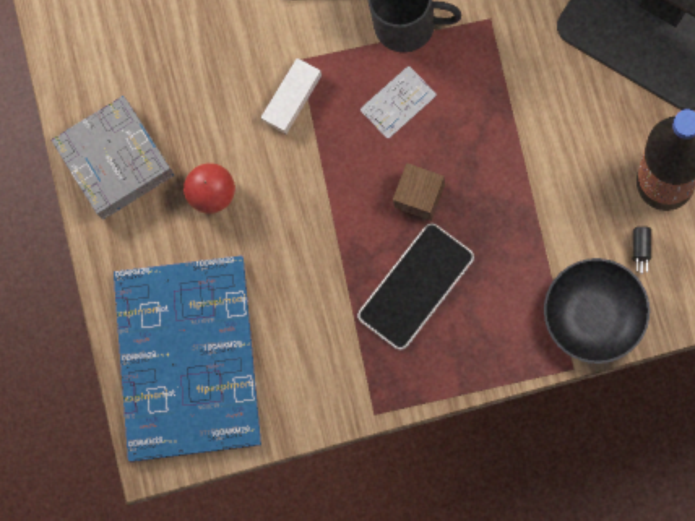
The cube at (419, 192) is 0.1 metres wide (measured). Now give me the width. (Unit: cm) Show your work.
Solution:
Real size ≈ 10.0 cm (as stated)
There's nothing to calculate: the width is 10.0 cm.
